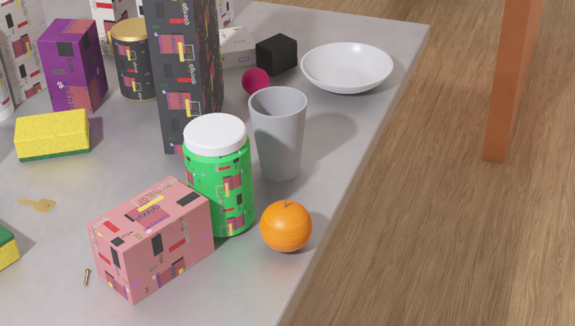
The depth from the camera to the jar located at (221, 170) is 872 millimetres.
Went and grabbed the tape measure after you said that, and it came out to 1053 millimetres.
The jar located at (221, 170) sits 1053 millimetres from the camera.
